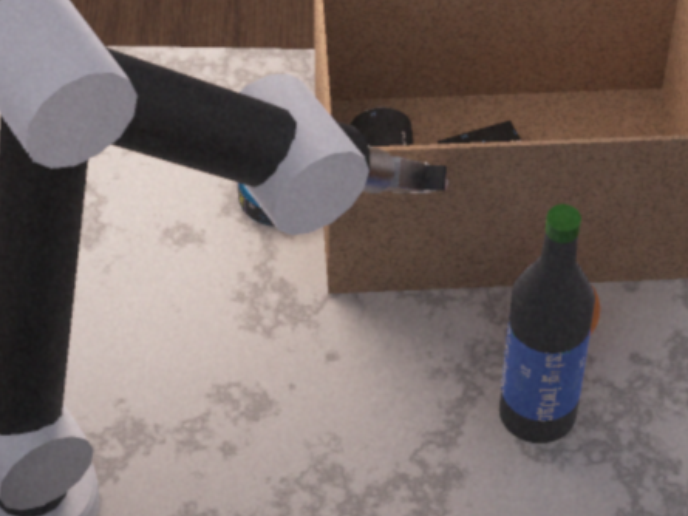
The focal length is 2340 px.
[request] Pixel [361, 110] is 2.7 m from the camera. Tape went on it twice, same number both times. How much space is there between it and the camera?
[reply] 2.7 m
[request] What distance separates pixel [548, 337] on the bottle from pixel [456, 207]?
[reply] approx. 0.22 m
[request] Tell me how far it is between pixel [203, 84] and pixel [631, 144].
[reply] approx. 0.54 m
